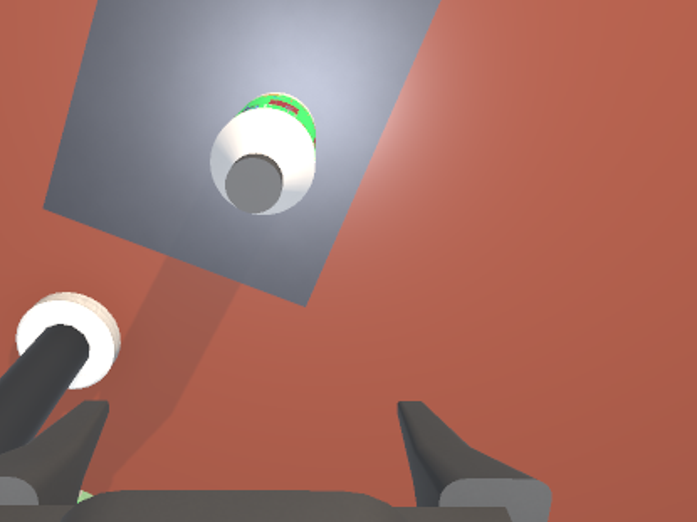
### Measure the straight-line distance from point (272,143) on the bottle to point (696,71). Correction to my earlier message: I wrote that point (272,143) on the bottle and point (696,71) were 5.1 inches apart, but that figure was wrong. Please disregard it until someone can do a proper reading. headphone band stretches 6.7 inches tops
13.6 inches

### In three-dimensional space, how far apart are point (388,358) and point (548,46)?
11.5 inches

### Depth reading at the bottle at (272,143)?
12.7 inches

